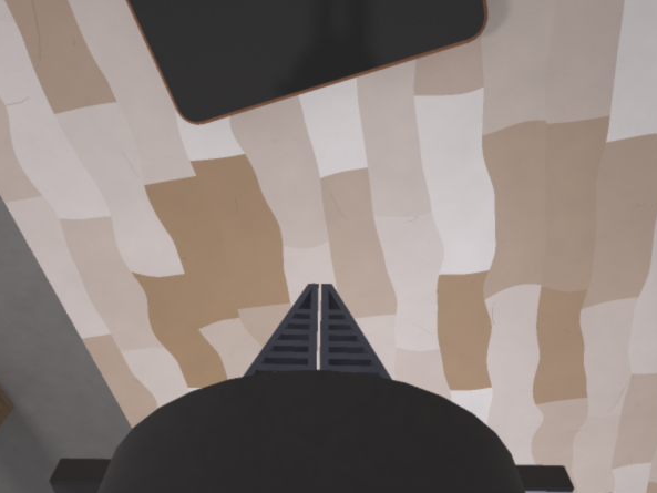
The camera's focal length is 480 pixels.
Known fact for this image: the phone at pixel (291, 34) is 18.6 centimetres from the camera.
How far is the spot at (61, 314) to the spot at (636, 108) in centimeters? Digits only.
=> 107.3
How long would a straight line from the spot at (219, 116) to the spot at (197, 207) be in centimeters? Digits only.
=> 4.9
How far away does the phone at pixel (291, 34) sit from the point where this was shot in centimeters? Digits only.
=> 18.6
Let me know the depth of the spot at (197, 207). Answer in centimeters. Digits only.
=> 23.2
